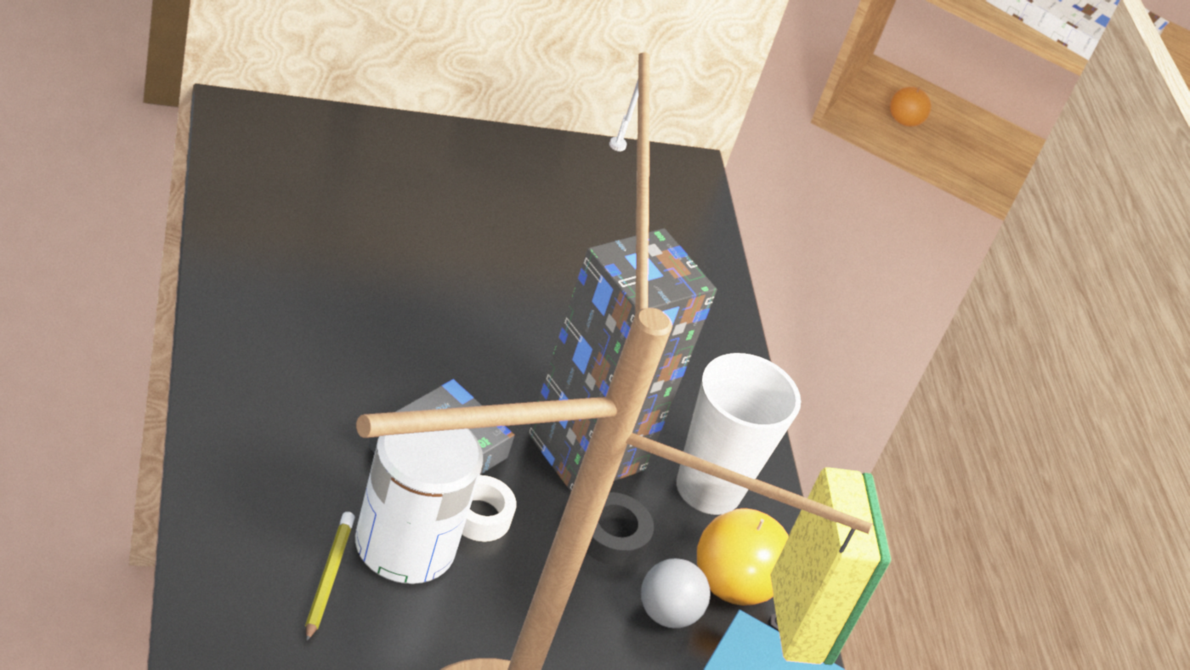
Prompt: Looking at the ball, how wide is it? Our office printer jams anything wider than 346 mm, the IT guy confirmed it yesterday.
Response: roughly 49 mm

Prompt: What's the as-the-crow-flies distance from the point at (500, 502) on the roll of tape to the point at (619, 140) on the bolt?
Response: roughly 392 mm

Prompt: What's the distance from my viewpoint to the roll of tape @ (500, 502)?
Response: roughly 1383 mm

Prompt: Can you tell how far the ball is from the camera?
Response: roughly 1316 mm

